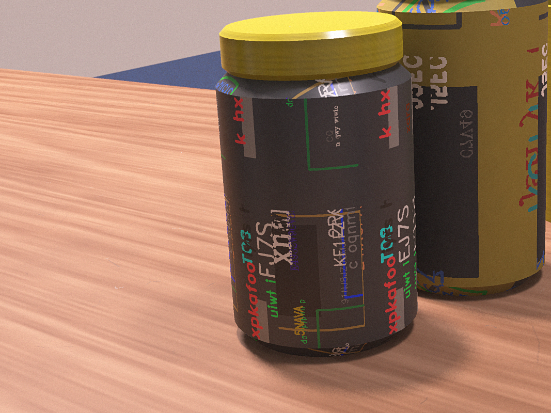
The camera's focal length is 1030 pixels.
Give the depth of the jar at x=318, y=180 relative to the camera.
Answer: ~33.5 cm.
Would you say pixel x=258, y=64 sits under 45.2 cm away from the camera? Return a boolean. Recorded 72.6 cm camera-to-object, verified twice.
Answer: False
